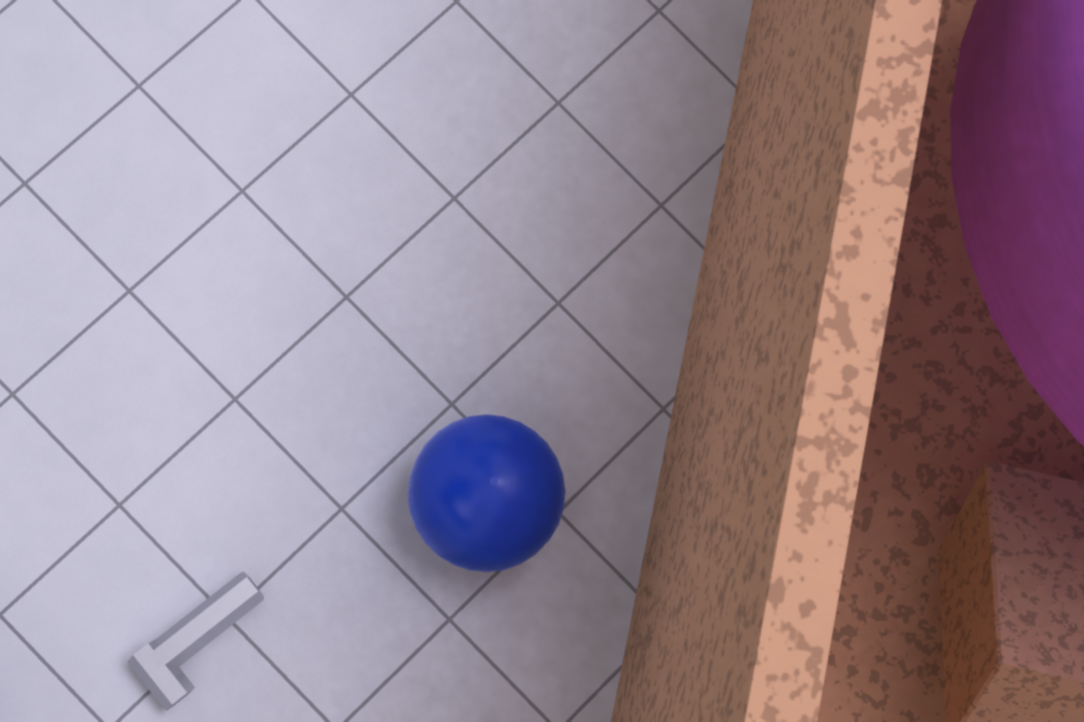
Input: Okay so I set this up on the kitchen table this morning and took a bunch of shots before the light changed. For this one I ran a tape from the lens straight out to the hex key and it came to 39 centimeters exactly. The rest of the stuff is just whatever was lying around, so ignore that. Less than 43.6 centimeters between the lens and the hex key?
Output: Yes
